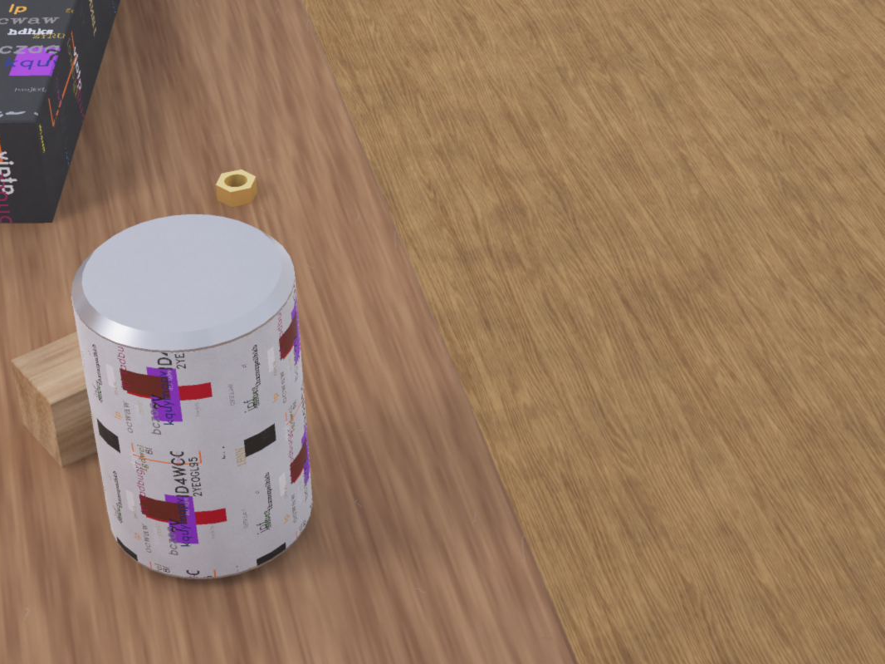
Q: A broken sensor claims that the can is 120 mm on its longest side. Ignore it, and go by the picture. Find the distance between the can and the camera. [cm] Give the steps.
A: Physical size ≈ 12.6 cm
Endpoints: (177, 215), (206, 579)
Apparent size = √((206 - 177)² + (579 - 215)²) = 365 px
Focal length ≈ 1900 px
Distance from the camera = focal length · physical size / apparent size = 1900 · 12.6 / 365 = 65.6 cm
